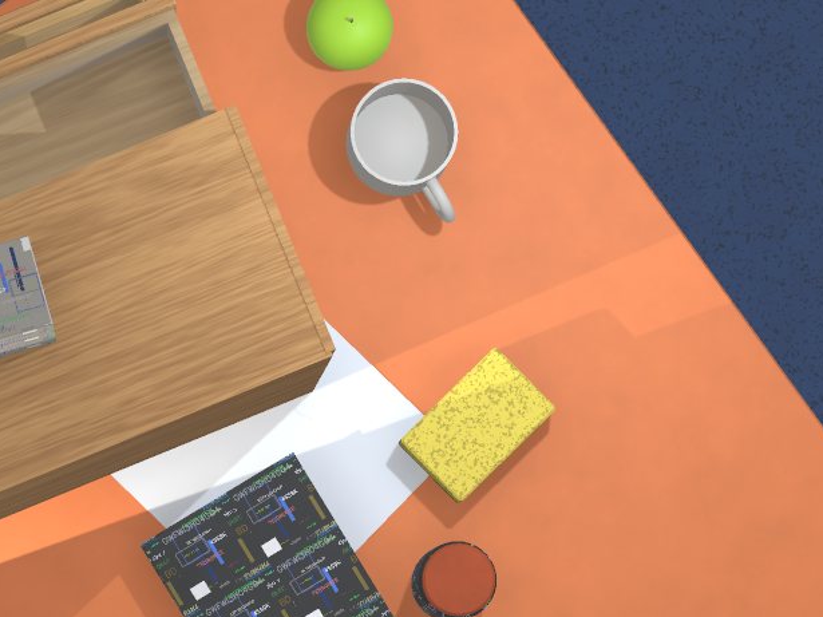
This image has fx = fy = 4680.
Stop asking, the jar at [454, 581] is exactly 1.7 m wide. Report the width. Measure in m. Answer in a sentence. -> It looks closer to 0.07 m, so I'd double-check that 1.7 m.
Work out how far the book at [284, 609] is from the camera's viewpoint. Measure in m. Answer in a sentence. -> It's roughly 3.79 m from the lens.
